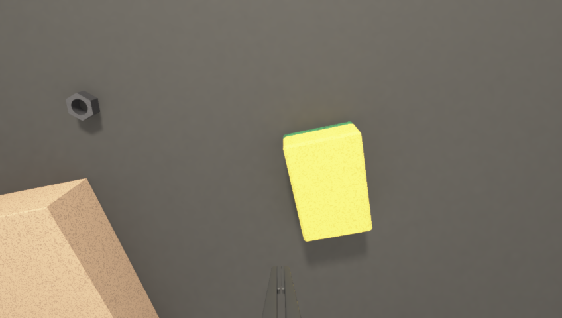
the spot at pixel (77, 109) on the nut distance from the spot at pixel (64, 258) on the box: 4.8 inches.
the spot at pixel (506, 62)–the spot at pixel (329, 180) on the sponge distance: 6.5 inches.
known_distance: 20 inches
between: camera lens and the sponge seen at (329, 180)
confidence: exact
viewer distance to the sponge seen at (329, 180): 20 inches.
